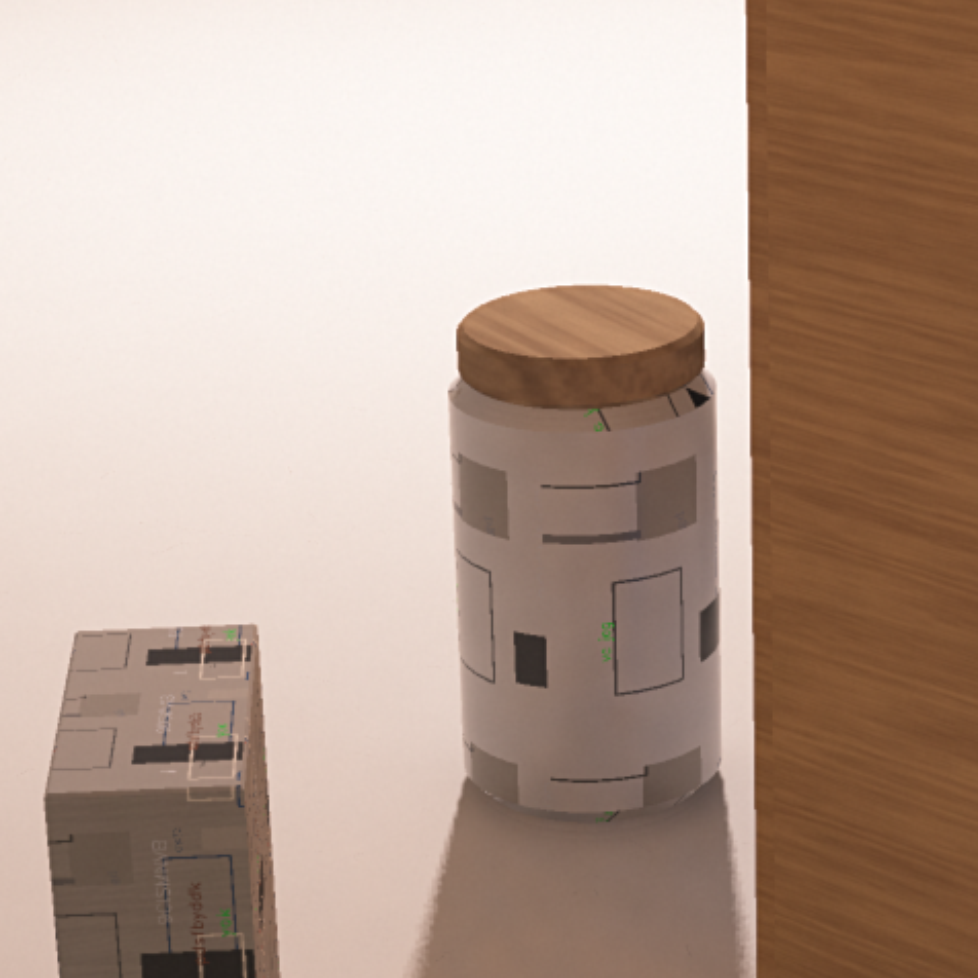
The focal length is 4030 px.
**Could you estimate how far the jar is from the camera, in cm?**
Roughly 113 centimetres.

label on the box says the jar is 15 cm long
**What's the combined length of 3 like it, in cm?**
45 centimetres.

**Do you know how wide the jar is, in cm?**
Roughly 7.3 centimetres.

